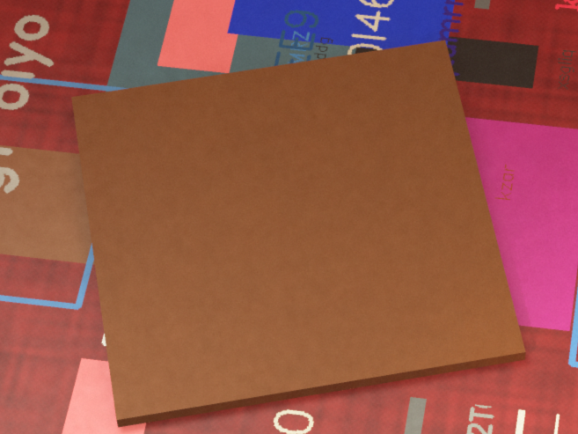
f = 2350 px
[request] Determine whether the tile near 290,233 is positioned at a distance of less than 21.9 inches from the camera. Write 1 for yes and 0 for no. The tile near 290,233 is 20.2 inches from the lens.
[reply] 1
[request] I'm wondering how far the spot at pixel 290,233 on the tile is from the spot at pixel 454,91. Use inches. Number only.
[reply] 2.1
